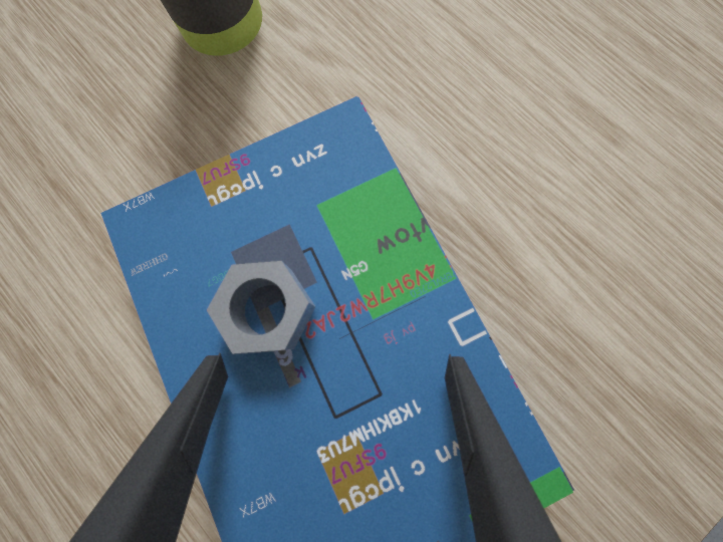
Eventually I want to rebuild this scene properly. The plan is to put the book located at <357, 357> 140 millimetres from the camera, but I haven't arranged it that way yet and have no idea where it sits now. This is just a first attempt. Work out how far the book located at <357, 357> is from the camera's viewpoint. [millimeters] 149
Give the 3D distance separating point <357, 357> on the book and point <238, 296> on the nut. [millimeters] 52
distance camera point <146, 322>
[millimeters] 154
